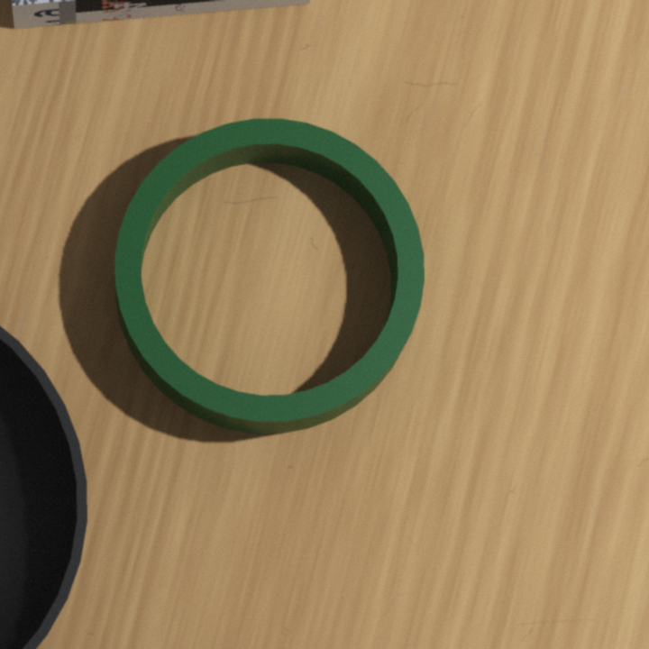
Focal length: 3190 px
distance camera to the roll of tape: 95.6 cm
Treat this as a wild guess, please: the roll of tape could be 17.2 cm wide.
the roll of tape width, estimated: 9.1 cm
